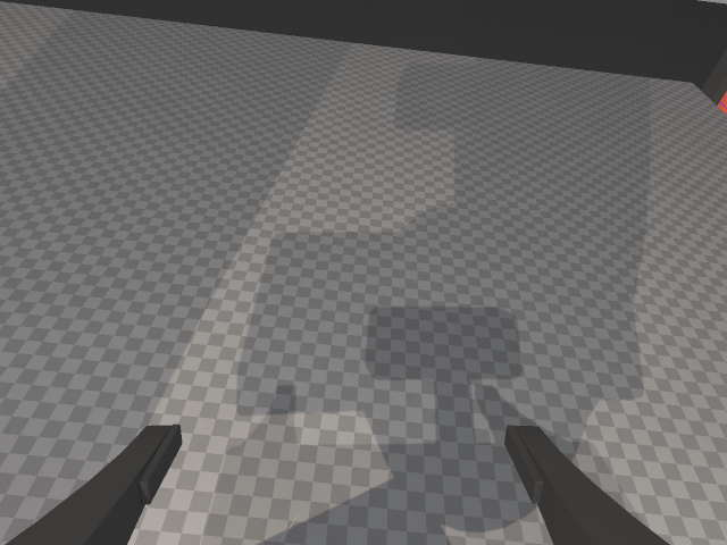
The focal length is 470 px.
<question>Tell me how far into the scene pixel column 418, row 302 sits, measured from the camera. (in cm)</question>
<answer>30.9 cm</answer>
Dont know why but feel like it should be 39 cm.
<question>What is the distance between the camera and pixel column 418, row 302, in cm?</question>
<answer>30.9 cm</answer>
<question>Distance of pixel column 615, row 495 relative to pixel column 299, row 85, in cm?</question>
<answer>47.4 cm</answer>
